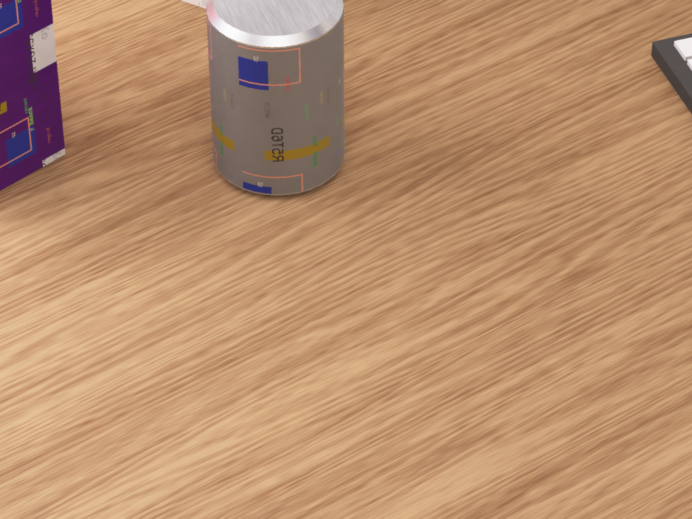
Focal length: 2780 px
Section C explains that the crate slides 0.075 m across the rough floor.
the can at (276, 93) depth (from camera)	1.5 m
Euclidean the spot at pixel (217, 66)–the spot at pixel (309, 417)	0.2 m
